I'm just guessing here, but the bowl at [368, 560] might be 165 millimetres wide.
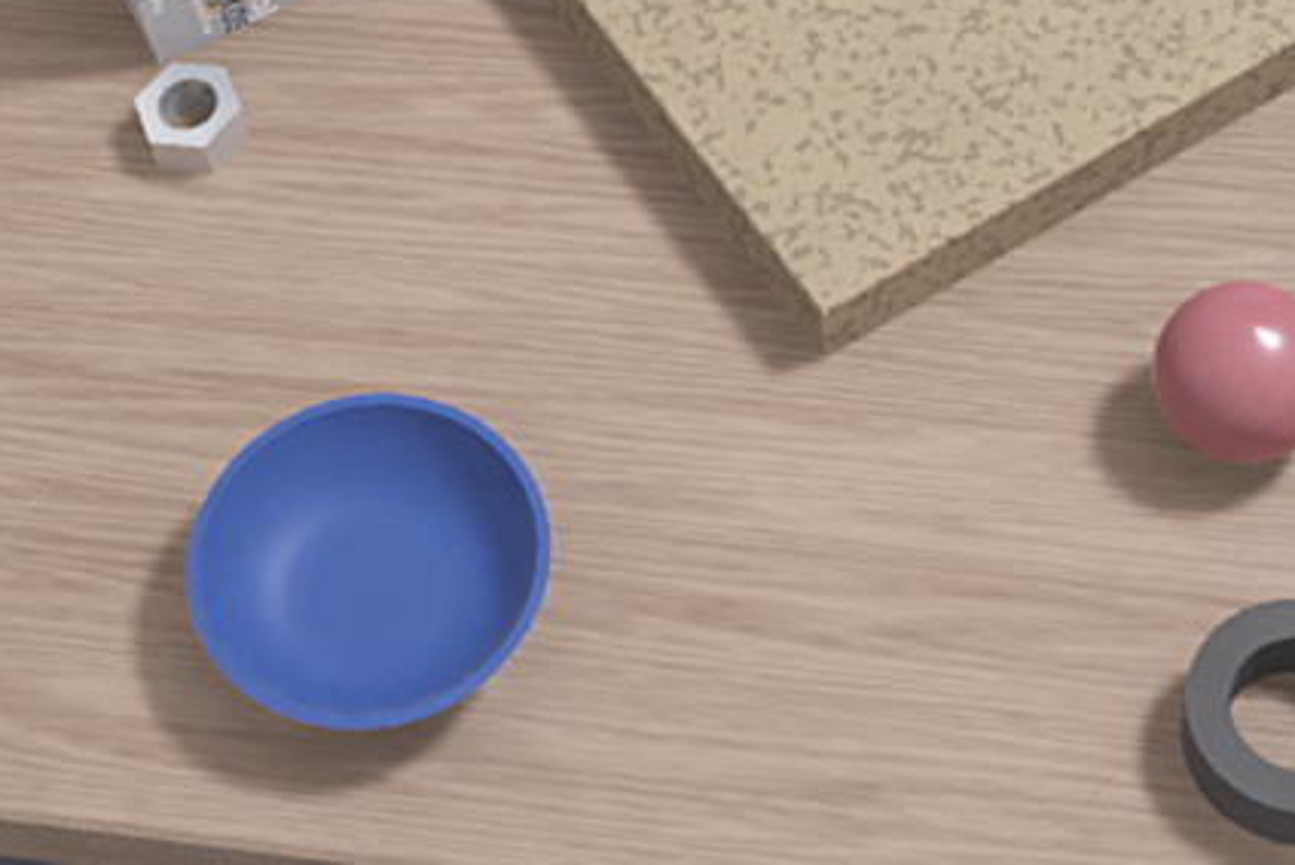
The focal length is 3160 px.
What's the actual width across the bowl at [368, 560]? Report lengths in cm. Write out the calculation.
Distance from the camera ≈ 75.0 cm
Edge pixels: (187, 560), (548, 560)
Apparent size = 548 − 187 = 361 px
Physical size = distance from the camera × apparent size / focal length = 75.0 × 361 / 3160 = 8.6 cm
